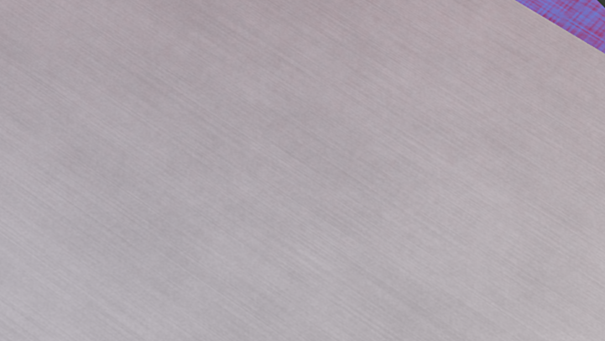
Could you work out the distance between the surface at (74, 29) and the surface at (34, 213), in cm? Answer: 6.4 cm
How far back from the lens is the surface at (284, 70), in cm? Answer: 54.8 cm
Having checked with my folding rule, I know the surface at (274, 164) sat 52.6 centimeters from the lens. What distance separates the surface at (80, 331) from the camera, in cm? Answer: 48.3 cm
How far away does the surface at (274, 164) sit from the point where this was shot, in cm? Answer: 52.6 cm
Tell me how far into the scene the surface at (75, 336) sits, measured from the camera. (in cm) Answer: 48.2 cm
